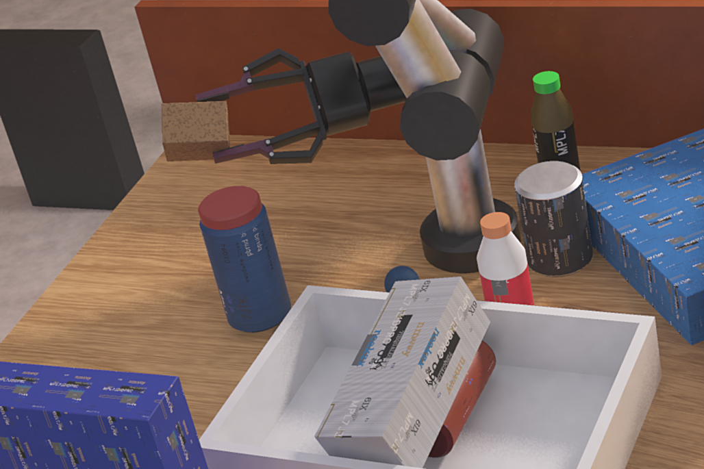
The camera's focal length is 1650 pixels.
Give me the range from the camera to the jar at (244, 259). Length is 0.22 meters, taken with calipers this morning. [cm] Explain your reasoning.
True size ≈ 22.0 cm (as stated)
Edges: (224, 187), (264, 330)
Size in pixels = √((264 - 224)² + (330 - 187)²) = 148 px
Depth = focal length · true size / size in pixels = 1650 · 22.0 / 148 = 245.3 cm
